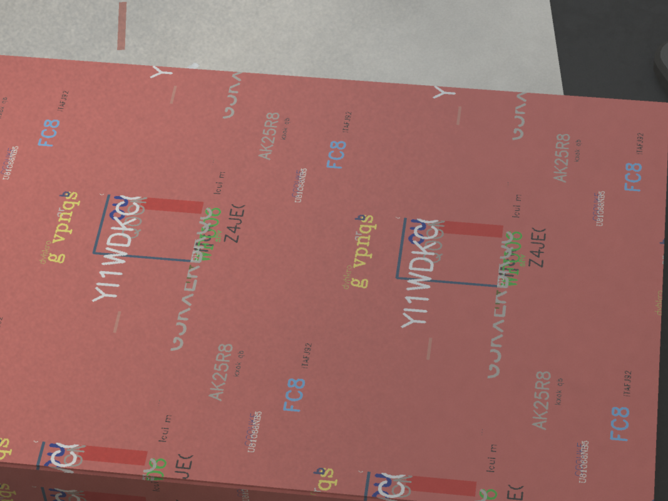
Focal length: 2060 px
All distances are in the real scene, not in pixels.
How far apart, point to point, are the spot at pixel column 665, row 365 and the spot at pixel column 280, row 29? Around 20.5 cm
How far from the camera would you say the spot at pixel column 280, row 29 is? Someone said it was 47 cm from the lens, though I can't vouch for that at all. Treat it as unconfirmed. Around 77.9 cm
